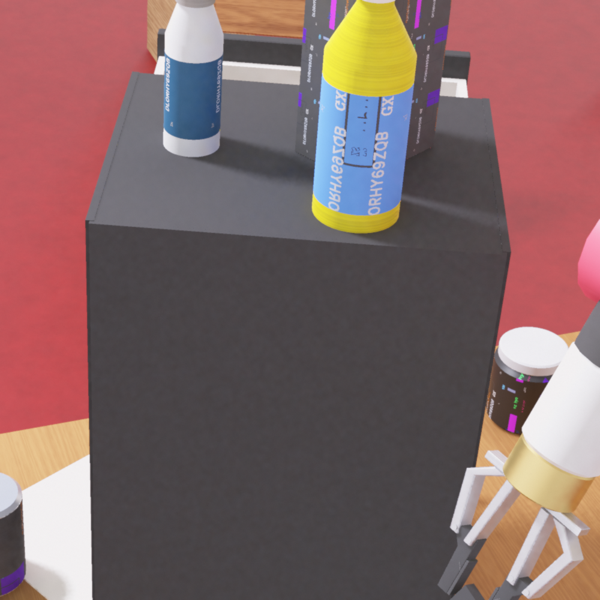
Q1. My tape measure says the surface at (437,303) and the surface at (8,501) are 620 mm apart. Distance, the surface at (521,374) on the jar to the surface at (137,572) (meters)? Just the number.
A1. 0.697

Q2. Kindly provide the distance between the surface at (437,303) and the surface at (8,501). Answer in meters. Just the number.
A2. 0.62

